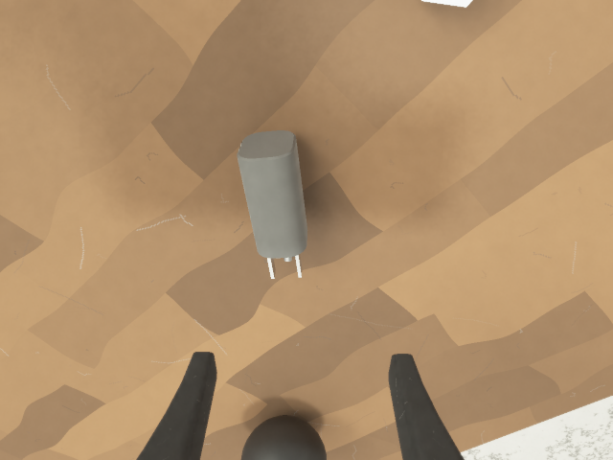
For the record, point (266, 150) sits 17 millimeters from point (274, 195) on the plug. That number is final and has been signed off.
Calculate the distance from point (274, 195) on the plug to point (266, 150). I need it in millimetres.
17 millimeters
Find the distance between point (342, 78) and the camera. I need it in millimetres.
162 millimeters
